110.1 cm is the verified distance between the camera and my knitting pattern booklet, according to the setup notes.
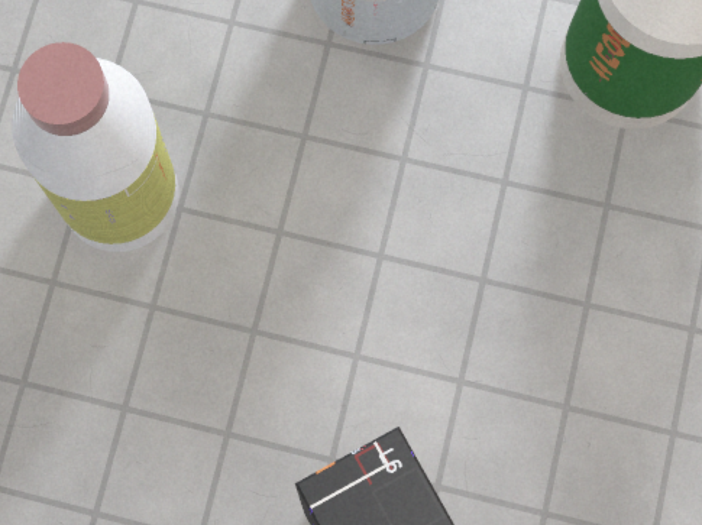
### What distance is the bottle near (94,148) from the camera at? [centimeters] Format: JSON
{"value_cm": 49.7}

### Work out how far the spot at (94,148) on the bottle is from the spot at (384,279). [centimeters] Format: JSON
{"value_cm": 16.1}

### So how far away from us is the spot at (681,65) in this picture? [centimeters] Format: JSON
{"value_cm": 54.8}

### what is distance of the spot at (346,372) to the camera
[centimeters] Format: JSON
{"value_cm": 59.8}

